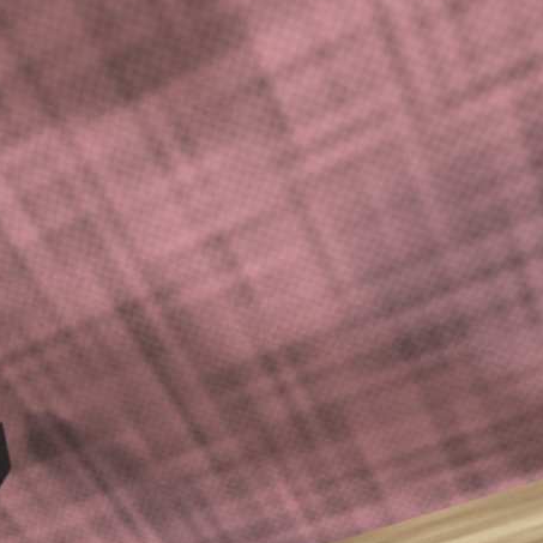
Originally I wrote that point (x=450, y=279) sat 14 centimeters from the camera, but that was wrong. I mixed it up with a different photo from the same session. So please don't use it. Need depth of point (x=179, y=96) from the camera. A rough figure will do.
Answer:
7 centimeters
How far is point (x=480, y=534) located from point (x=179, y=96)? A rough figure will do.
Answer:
10 centimeters
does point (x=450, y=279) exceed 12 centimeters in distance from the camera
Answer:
nope
